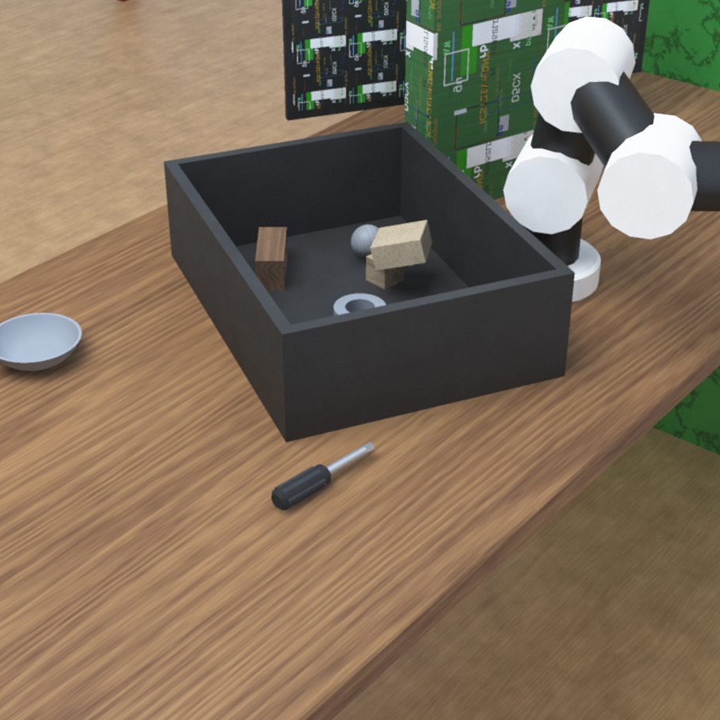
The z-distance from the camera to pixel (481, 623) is 1.97 meters.
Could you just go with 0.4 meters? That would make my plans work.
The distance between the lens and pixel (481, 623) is 1.97 meters.
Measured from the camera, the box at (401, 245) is 1.47 meters away.
